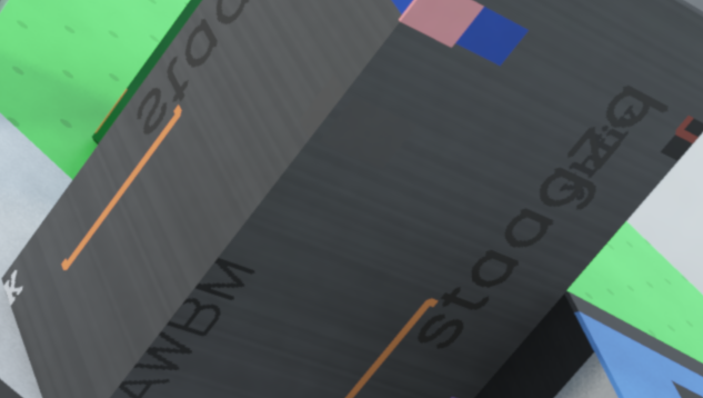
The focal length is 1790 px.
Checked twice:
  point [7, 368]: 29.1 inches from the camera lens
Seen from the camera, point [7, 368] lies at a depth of 29.1 inches.
